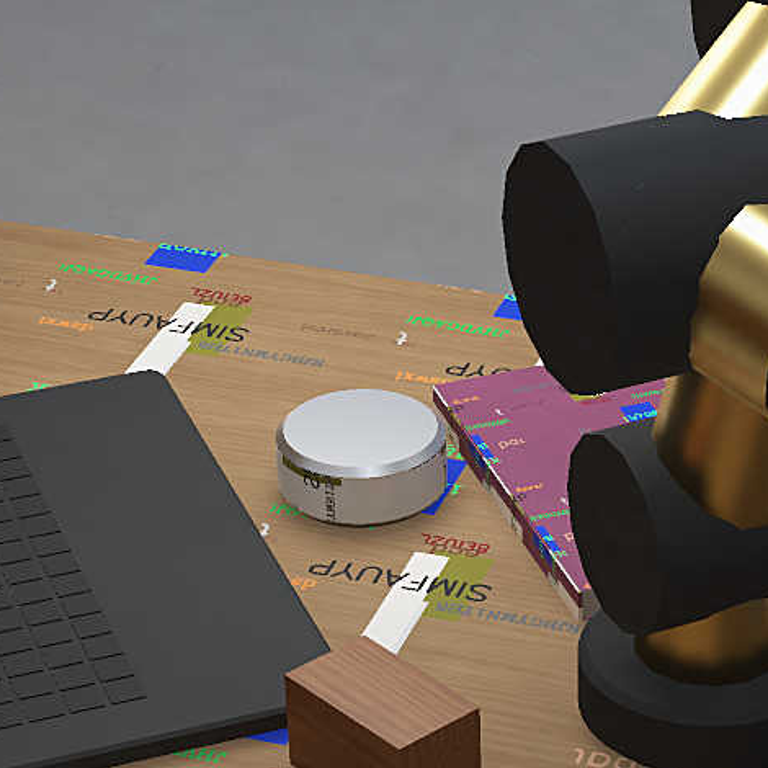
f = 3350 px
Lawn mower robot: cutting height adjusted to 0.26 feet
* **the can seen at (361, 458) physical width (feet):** 0.3
